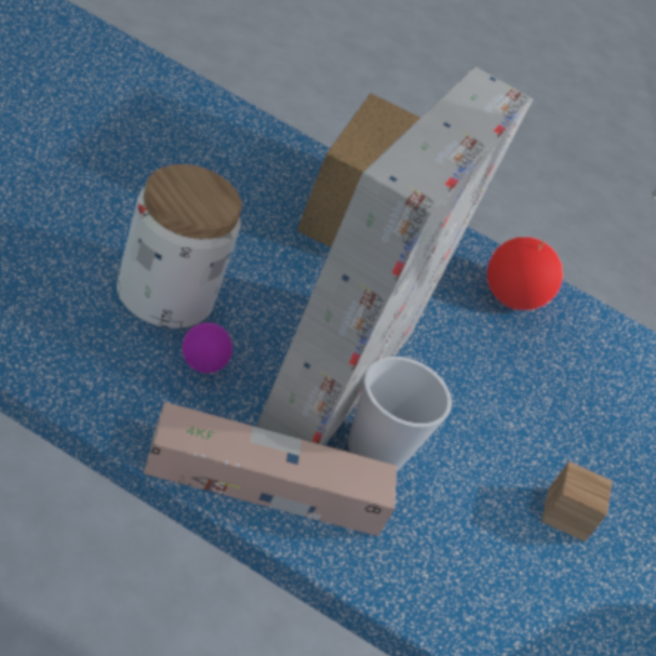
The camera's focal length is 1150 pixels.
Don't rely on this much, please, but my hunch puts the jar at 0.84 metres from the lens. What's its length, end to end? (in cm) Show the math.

Distance ≈ 97.9 cm
Endpoints: (152, 321), (203, 168)
Span in pixels = sqrt((203 - 152)^2 + (321 - 168)^2) = 161 px
Real span = distance * span in pixels / focal length = 97.9 * 161 / 1150 = 13.7 cm
